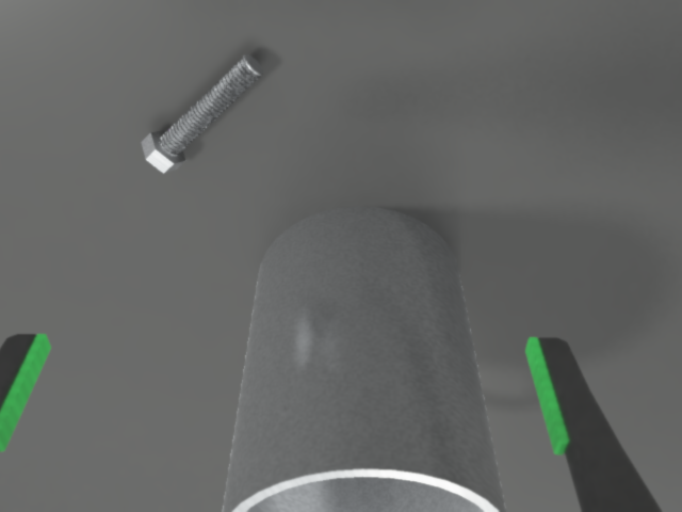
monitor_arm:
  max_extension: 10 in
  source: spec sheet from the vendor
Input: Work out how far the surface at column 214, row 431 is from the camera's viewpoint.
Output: approx. 13 in
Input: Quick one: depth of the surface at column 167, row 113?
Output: approx. 8.6 in
